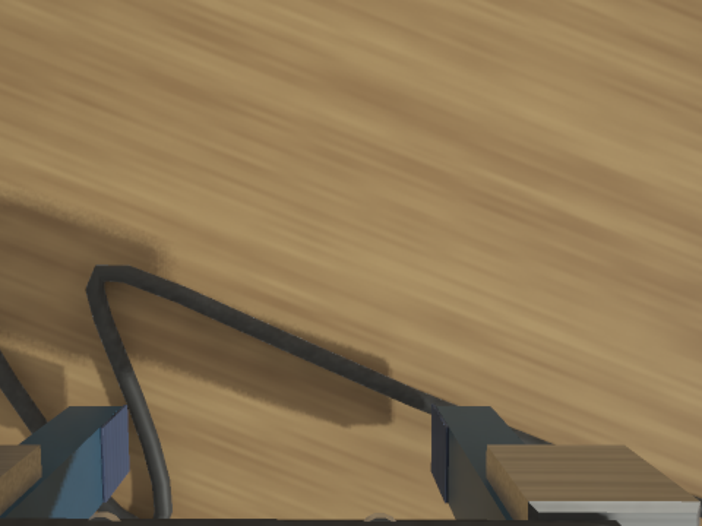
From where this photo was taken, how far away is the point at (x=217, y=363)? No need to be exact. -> 14 cm.
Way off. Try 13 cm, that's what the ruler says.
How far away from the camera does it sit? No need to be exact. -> 13 cm.
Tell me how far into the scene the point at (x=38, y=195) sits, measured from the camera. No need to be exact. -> 13 cm.
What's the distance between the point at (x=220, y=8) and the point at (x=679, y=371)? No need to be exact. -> 13 cm.
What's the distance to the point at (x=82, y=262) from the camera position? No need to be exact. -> 13 cm.
